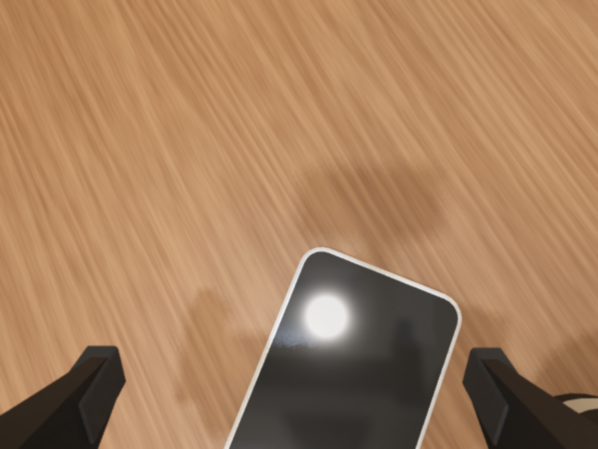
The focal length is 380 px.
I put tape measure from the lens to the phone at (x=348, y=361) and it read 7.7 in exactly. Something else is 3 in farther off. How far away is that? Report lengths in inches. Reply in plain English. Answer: It works out to 10.7 in.
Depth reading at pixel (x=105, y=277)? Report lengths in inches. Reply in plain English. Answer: The depth is 8.8 in.
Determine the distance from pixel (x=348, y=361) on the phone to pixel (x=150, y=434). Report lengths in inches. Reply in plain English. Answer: I get 4.6 in.
